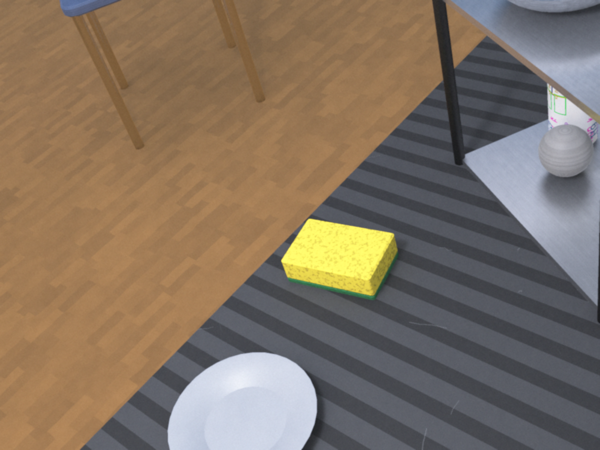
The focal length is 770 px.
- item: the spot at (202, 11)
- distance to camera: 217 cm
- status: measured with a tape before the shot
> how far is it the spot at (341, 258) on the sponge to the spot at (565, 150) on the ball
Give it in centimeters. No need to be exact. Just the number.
20
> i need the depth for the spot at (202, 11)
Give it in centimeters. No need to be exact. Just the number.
217
